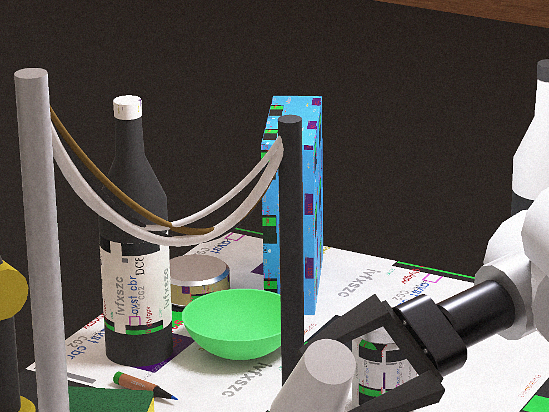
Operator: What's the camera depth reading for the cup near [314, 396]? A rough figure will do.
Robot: 1.7m
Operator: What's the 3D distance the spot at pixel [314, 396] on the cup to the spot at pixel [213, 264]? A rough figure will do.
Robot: 0.6m
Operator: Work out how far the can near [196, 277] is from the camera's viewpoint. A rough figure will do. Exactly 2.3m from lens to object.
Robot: 2.3m
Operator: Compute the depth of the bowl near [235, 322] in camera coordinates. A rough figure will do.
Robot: 2.2m
